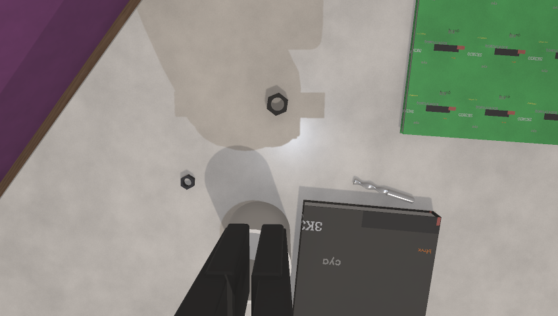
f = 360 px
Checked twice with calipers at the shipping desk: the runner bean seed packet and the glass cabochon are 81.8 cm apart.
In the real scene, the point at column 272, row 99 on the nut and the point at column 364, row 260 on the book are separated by 18.2 cm, point to point.
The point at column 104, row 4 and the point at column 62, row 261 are 77.7 cm apart.
